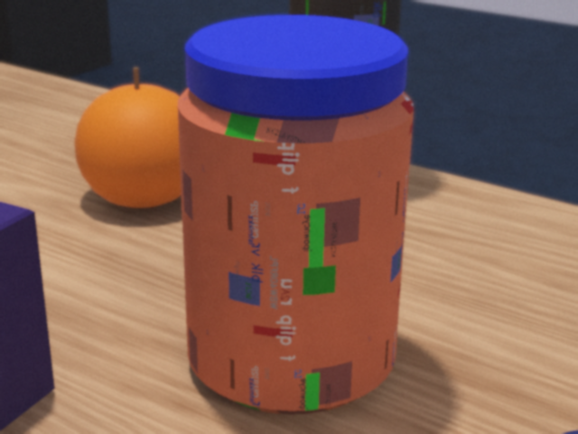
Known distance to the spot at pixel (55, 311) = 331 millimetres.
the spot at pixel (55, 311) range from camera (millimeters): 331
